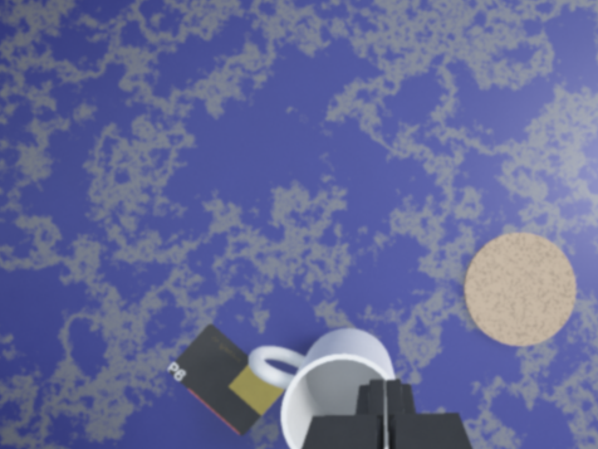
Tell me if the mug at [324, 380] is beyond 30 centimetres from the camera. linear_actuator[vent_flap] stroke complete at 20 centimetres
yes
